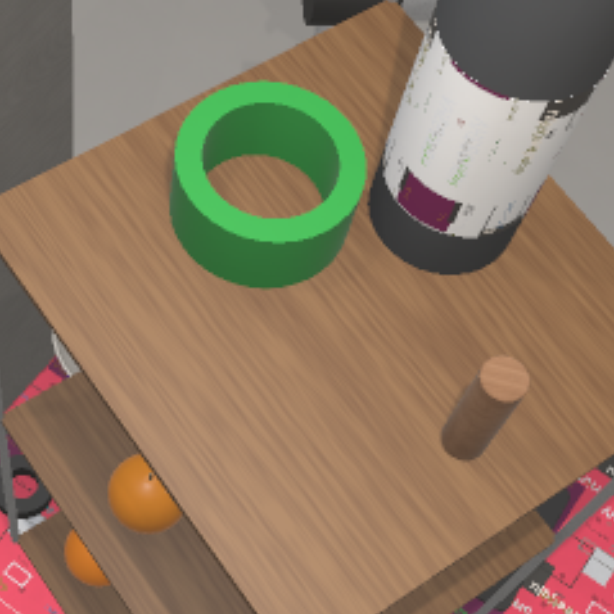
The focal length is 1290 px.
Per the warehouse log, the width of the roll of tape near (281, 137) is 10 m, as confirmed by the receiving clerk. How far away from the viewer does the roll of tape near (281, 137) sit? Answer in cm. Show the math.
10 m can't be right, so I'll go by the picture.
Actual size ≈ 10.0 cm
Endpoints: (176, 155), (352, 214)
Size in pixels = √((352 - 176)² + (214 - 155)²) = 186 px
Distance = focal length × actual size / size in pixels = 1290 × 10.0 / 186 = 69.4 cm
